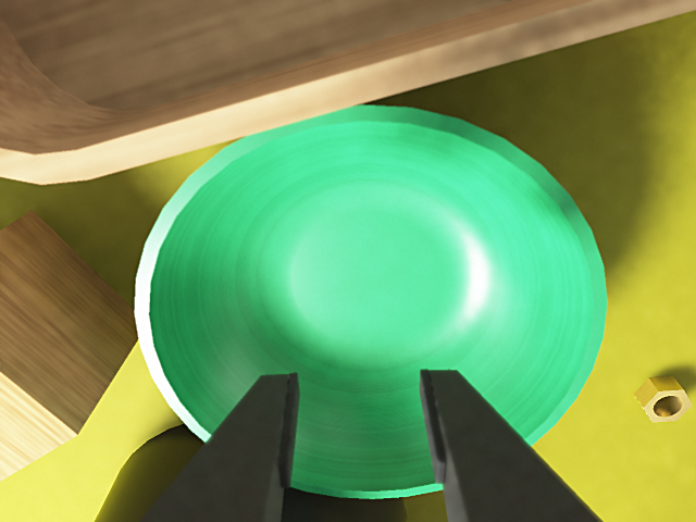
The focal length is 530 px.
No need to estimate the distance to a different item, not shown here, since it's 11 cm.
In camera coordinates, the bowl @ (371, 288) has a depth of 15 cm.
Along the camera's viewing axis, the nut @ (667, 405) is 16.9 cm out.
